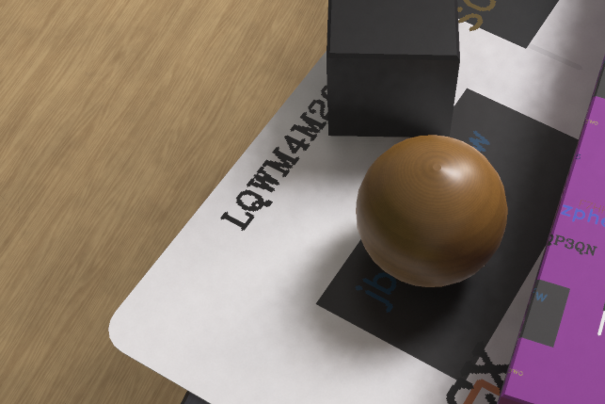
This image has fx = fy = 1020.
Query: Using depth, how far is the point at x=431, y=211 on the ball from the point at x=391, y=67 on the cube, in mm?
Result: Around 72 mm
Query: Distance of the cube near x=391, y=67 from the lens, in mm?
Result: Around 392 mm
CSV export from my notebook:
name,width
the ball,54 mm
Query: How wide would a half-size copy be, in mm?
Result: 27 mm
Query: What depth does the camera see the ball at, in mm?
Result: Around 349 mm
